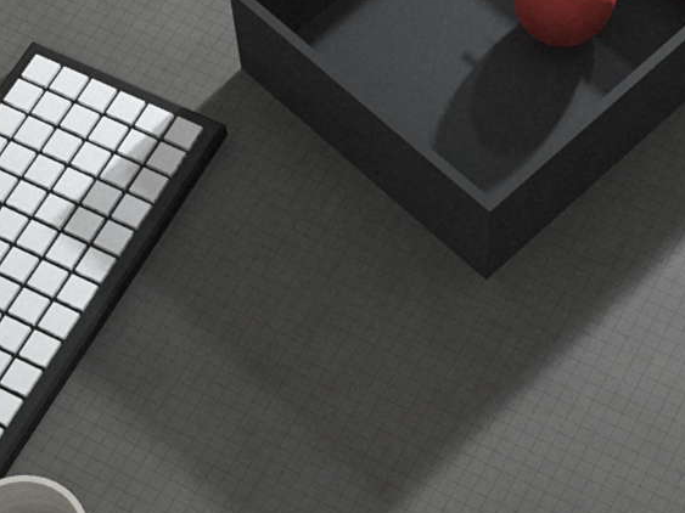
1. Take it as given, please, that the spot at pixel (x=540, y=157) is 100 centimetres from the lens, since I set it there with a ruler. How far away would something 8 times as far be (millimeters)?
8000
